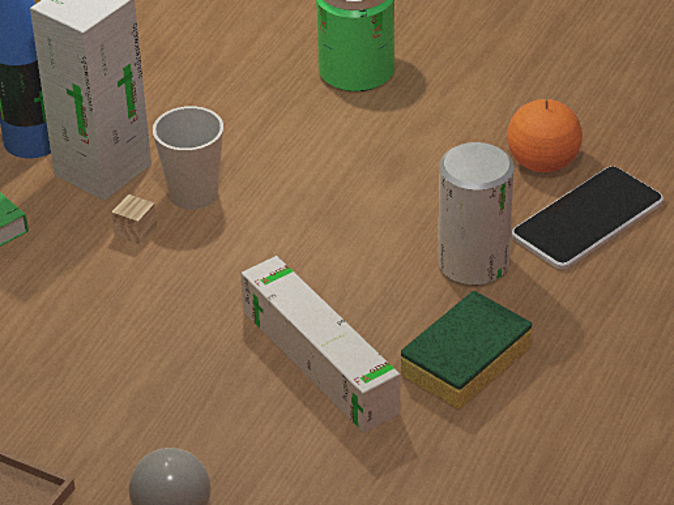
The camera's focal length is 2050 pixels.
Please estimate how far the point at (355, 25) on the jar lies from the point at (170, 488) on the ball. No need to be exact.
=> Just about 0.6 metres.
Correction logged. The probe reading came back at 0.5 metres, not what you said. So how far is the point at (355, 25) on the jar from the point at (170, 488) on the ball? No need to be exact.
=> It comes to 0.5 metres.
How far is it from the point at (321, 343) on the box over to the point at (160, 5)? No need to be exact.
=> Straight line: 0.5 metres.
